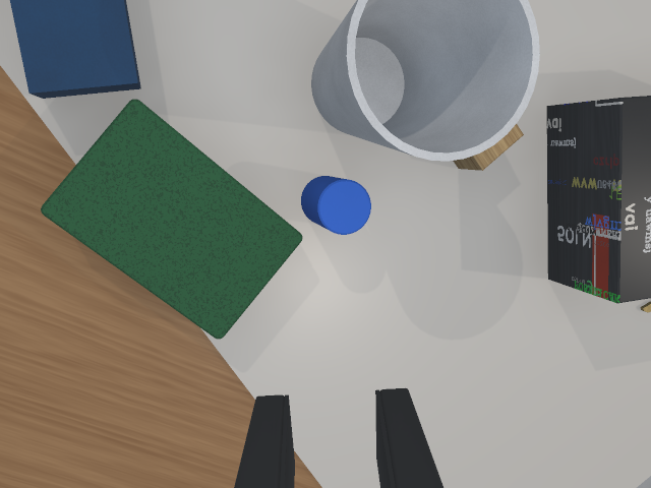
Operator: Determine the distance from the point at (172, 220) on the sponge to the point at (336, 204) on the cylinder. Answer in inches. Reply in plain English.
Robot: That's roughly 3 in.
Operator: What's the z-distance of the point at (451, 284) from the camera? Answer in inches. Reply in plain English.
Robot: 13.5 in, roughly.
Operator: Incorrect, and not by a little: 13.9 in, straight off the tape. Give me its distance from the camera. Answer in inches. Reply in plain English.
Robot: From what you told me, 13.9 in.
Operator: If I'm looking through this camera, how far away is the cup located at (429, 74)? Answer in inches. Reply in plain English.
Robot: The camera is 11.7 in from the cup located at (429, 74).
